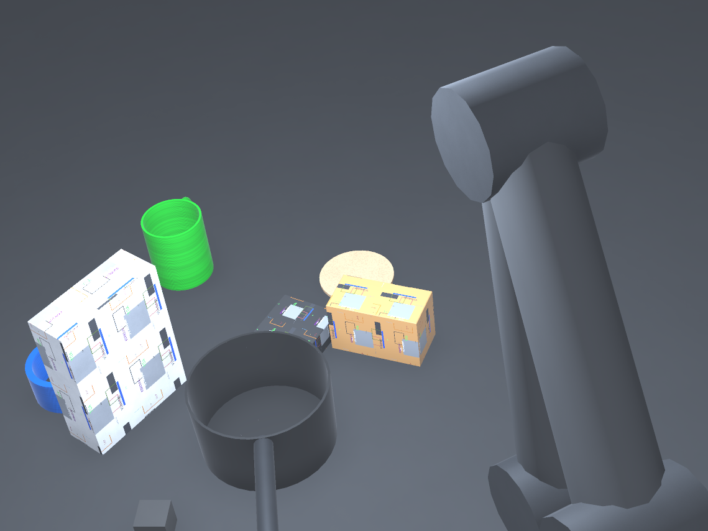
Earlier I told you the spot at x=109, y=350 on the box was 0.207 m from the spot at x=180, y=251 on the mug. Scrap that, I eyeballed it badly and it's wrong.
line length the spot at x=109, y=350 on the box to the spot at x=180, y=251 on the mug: 0.26 m
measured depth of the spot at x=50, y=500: 1.416 m
